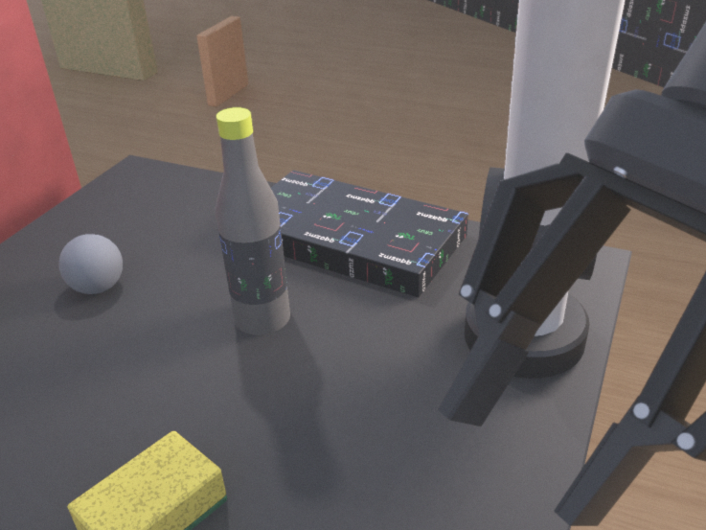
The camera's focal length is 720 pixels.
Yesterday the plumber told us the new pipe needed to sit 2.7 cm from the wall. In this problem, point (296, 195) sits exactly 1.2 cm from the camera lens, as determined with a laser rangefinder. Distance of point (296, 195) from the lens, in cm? I think there's been a mix-up: it looks like 91.8 cm, not 1.2 cm.
